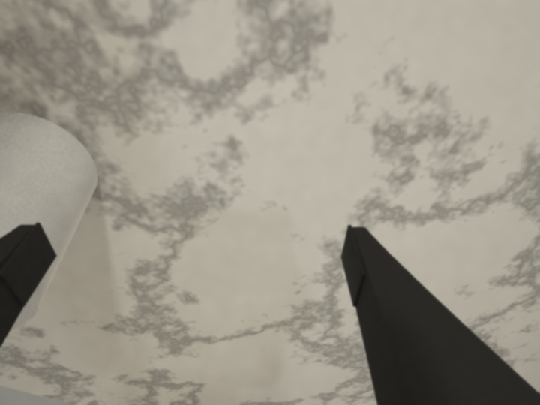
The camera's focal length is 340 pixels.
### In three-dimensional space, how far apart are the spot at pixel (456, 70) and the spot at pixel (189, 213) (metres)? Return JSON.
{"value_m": 0.129}

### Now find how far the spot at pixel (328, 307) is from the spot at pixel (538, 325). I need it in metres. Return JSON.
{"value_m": 0.186}

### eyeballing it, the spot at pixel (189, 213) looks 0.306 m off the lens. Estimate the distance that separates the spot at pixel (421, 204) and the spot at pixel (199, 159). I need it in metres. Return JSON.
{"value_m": 0.114}

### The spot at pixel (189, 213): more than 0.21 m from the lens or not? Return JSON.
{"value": false}

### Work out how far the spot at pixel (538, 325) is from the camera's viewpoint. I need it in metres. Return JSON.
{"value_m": 0.278}

